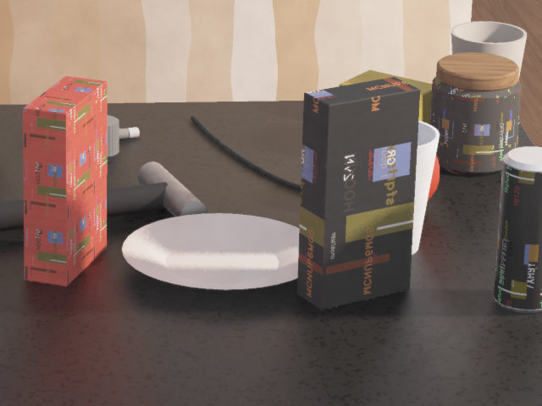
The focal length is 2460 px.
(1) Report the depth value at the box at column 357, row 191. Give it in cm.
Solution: 205 centimeters
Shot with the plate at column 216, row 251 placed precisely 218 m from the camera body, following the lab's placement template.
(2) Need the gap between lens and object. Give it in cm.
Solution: It looks closer to 218 centimeters, so I'd double-check that 218 m.
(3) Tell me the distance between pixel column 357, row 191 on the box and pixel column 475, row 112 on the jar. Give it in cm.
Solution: 34 centimeters
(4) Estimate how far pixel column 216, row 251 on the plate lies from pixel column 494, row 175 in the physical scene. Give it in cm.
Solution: 35 centimeters
